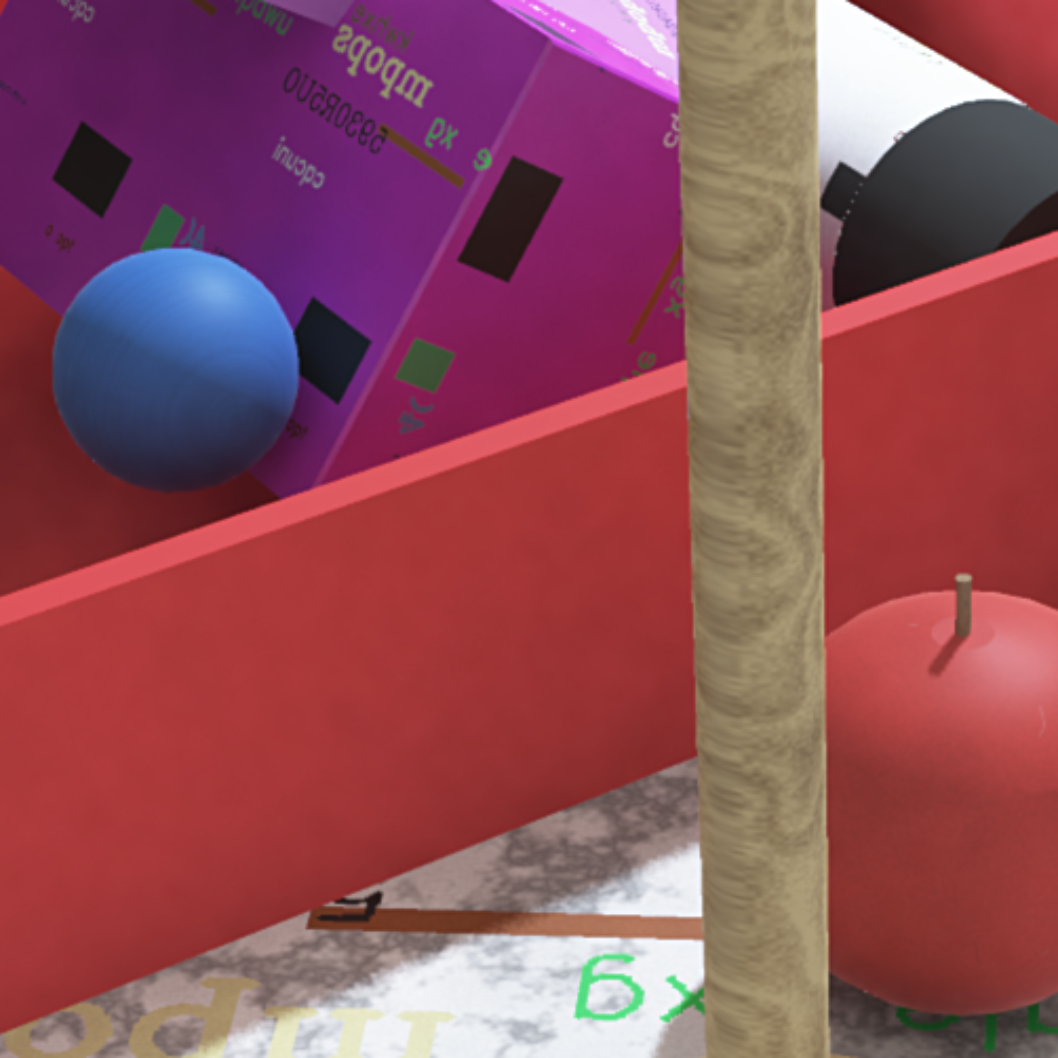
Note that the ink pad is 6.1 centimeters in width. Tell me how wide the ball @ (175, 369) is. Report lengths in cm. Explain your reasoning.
Distance ≈ 78.0 cm
Edge pixels: (53, 370), (298, 370)
Span in pixels = 298 - 53 = 245 px
Focal length ≈ 4520 px
Actual span = distance × span in pixels / focal length = 78.0 × 245 / 4520 = 4.2 cm
